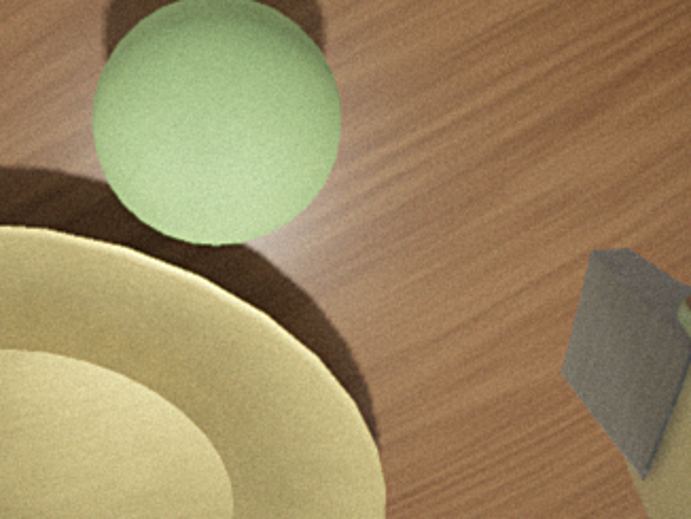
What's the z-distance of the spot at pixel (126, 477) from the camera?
About 234 mm.

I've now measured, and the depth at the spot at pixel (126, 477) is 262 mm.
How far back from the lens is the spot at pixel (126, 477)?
I'll go with the given 262 mm.

